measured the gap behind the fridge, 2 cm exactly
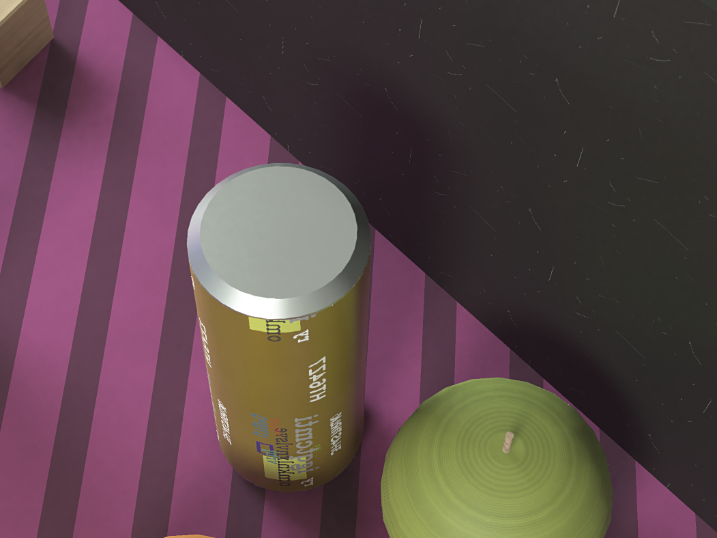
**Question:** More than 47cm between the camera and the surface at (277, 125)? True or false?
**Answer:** true

